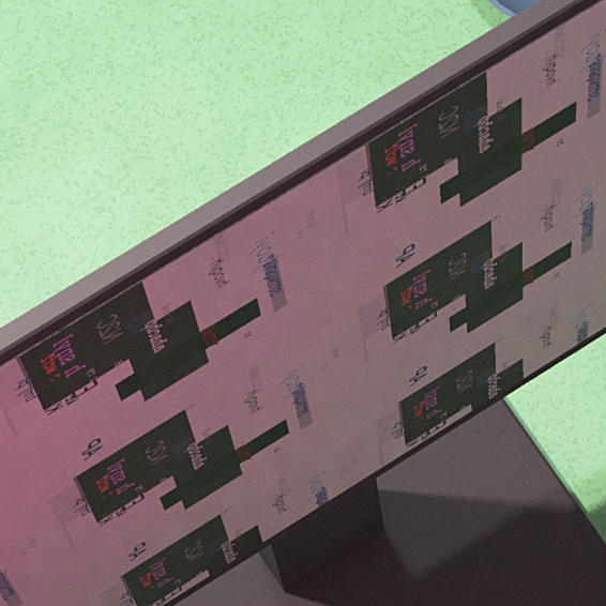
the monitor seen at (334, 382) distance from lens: 115.1 centimeters
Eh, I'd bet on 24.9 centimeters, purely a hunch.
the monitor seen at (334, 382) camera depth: 115.1 centimeters
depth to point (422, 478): 140.6 centimeters
